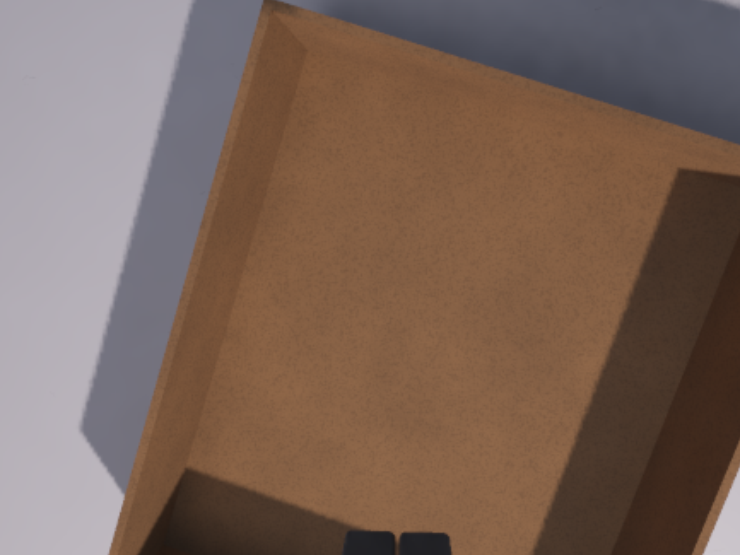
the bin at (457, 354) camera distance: 30cm.
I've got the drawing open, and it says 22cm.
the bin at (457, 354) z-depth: 22cm.
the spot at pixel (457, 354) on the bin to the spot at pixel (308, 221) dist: 7cm.
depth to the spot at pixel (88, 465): 25cm.
